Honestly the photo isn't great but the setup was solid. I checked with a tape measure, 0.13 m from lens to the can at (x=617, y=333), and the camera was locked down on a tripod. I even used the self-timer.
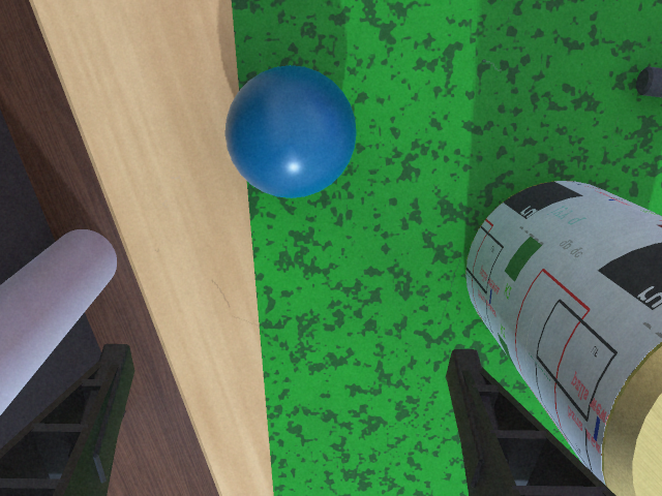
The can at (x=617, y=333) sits 0.13 m from the camera.
